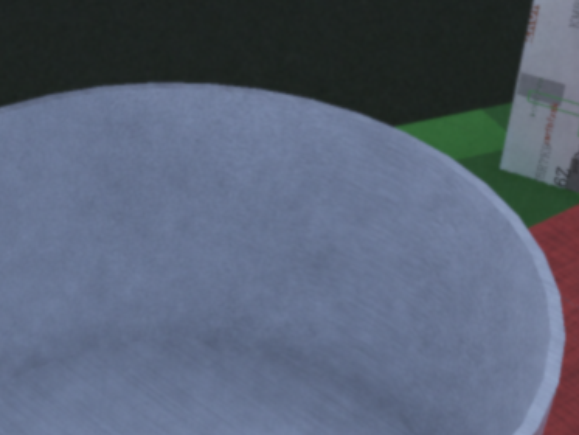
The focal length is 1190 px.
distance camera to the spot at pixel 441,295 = 33 cm
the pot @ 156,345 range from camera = 38 cm
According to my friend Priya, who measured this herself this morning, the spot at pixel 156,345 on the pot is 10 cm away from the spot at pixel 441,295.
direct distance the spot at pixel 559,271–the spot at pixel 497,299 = 14 cm
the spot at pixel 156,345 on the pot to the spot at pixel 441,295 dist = 10 cm
